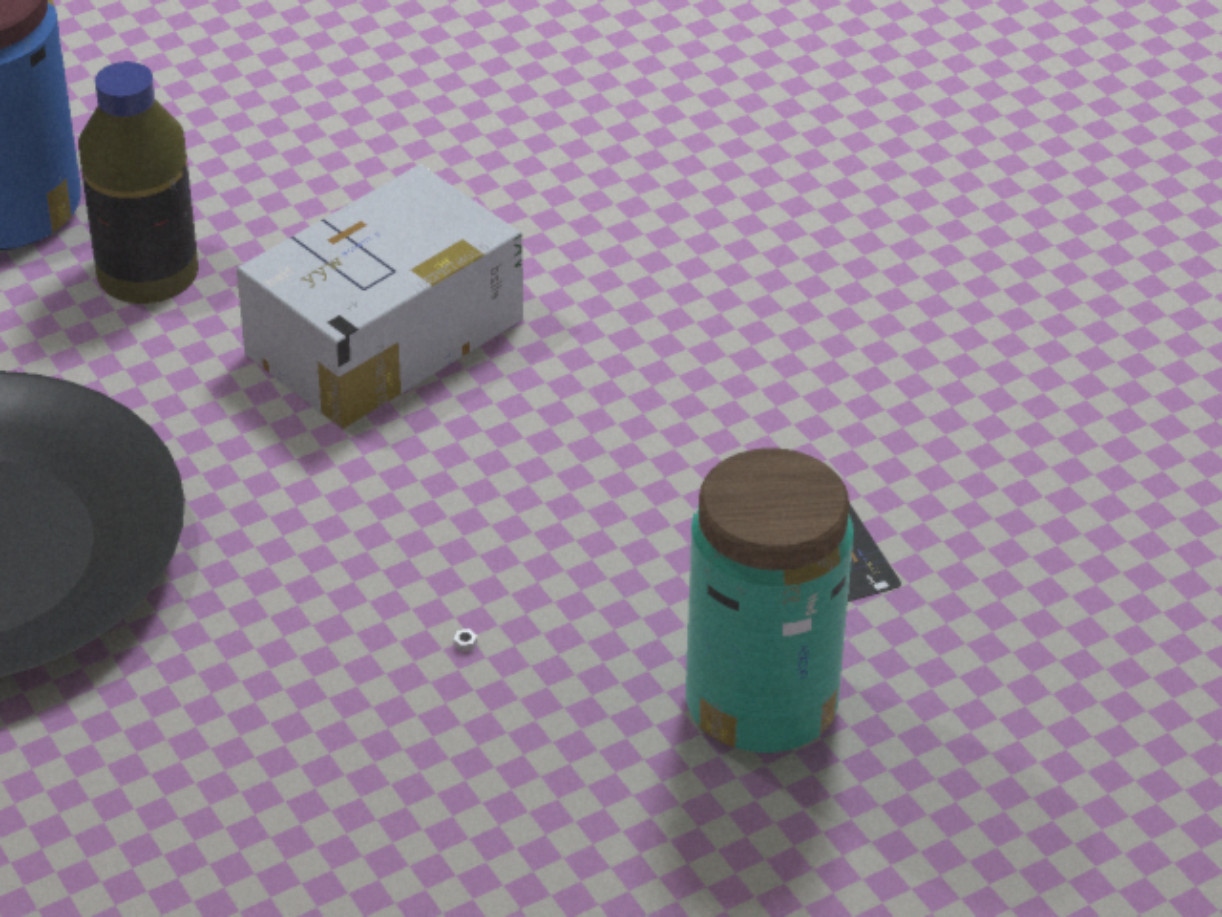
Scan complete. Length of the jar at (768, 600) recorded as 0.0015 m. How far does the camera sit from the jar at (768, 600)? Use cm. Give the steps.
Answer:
0.0015 m can't be right, so I'll go by the picture.
Physical size ≈ 14.4 cm
Opposite edges: (761, 752), (776, 448)
Apparent size = √((776 - 761)² + (752 - 448)²) = 304 px
Focal length ≈ 3090 px
Distance from the camera = focal length · physical size / apparent size = 3090 · 14.4 / 304 = 146.4 cm
